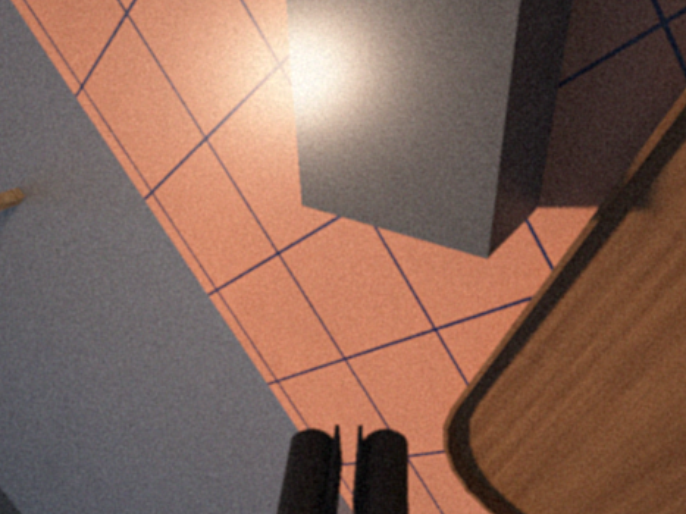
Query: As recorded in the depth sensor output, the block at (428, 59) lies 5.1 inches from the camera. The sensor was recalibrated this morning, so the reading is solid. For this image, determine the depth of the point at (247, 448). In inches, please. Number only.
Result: 66.5
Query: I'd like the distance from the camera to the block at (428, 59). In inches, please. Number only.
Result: 5.1
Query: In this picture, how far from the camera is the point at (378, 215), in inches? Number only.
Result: 6.2
